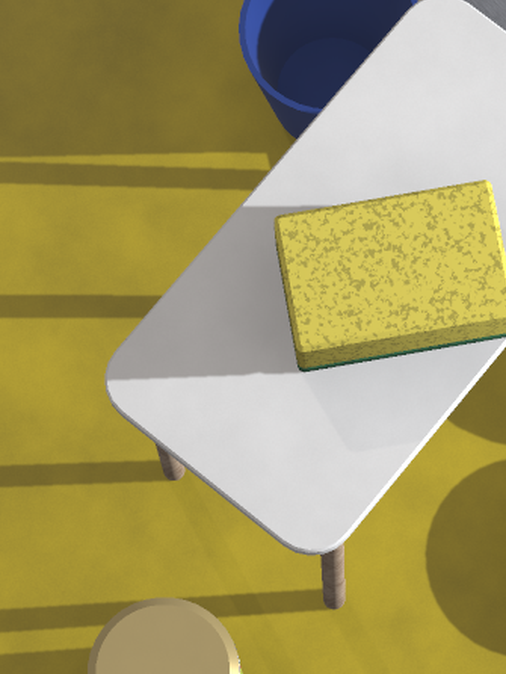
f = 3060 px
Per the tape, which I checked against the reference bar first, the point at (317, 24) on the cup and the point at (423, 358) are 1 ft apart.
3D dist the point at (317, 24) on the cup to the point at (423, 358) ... 1 ft
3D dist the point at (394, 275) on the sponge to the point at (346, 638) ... 1 ft
